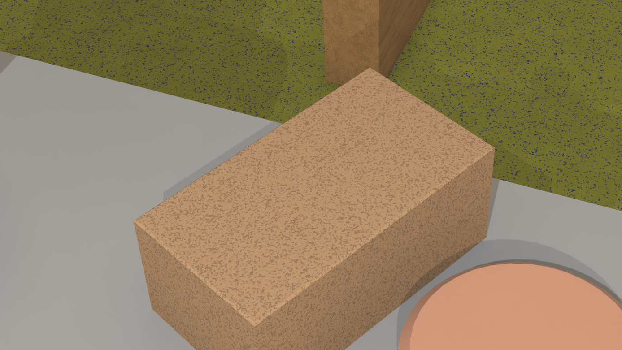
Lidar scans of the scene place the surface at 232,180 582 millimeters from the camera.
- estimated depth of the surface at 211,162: 690 millimeters
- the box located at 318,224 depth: 560 millimeters
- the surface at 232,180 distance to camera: 582 millimeters
